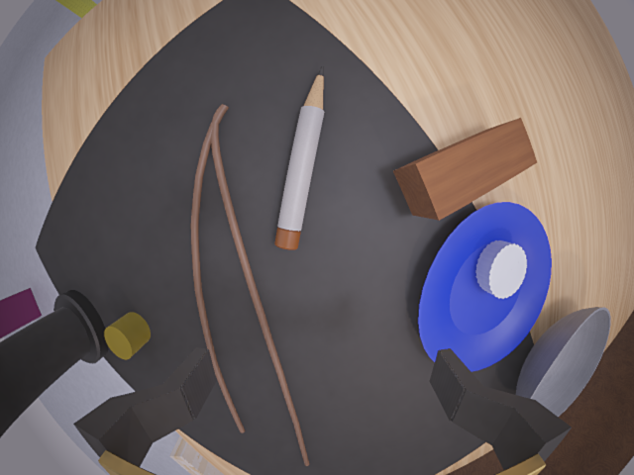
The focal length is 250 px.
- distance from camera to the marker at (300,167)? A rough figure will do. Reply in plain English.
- The camera sees the marker at (300,167) at a depth of 16 cm.
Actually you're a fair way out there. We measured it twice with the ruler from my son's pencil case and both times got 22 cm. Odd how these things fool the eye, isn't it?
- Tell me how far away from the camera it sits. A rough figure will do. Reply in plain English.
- In camera coordinates, the marker at (300,167) has a depth of 22 cm.
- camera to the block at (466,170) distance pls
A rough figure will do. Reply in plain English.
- Measured from the camera, the block at (466,170) is 19 cm away.
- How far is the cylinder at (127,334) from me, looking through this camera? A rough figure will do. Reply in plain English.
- The camera is separated from the cylinder at (127,334) by 22 cm.
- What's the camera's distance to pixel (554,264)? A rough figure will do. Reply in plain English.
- The camera sees pixel (554,264) at a depth of 27 cm.
